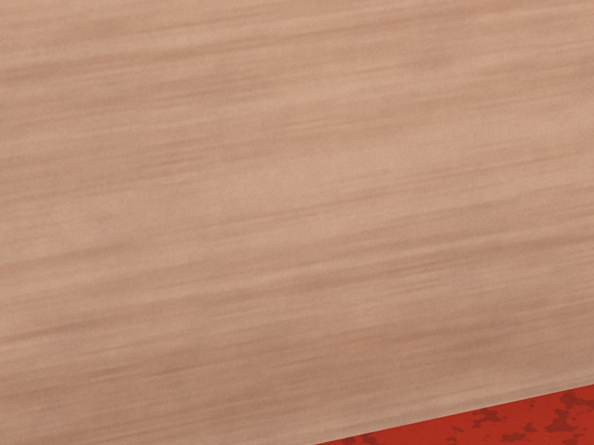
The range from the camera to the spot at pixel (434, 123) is 59.3 cm.
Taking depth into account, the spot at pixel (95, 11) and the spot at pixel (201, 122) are 4.4 cm apart.
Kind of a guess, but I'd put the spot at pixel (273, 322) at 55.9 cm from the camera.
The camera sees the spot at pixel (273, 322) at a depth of 60.5 cm.
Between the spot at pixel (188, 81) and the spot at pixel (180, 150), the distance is 1.9 cm.
